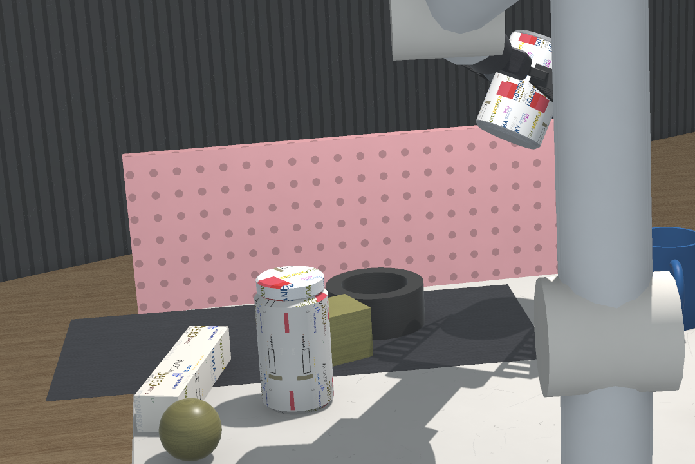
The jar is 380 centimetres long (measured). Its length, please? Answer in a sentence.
I think there's been a mix-up: it looks like 14 centimetres, not 380 centimetres.
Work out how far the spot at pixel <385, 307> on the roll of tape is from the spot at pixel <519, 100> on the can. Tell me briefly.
Close to 27 centimetres.
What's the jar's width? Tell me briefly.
Approximately 7 centimetres.
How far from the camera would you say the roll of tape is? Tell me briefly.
About 151 centimetres.
